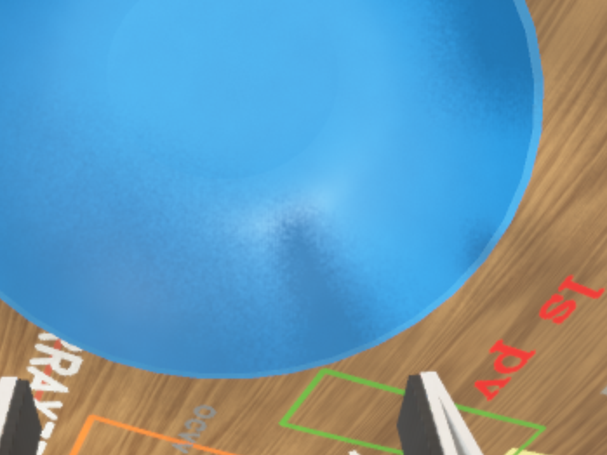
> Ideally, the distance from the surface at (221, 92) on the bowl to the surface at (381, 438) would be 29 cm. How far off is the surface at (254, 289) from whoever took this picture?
About 26 cm from the camera.
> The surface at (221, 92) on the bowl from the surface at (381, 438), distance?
About 22 cm apart.
